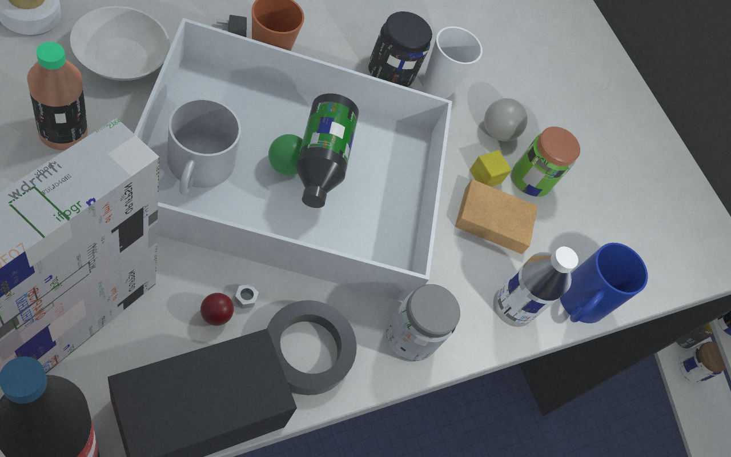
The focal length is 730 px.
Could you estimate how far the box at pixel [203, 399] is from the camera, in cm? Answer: Approximately 76.3 centimetres
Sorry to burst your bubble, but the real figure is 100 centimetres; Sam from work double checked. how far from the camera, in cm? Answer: 100 centimetres
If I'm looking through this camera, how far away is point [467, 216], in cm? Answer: Approximately 136 centimetres
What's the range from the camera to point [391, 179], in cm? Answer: Approximately 139.7 centimetres
